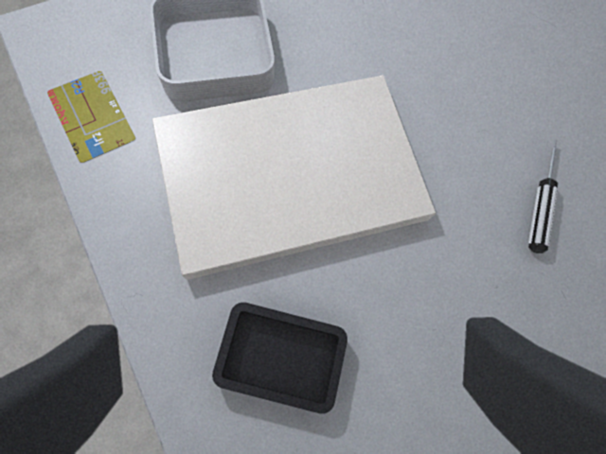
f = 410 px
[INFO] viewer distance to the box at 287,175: 359 mm
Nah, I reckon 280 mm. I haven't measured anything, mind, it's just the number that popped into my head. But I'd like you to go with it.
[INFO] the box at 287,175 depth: 359 mm
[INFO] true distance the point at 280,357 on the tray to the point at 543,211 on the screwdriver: 270 mm
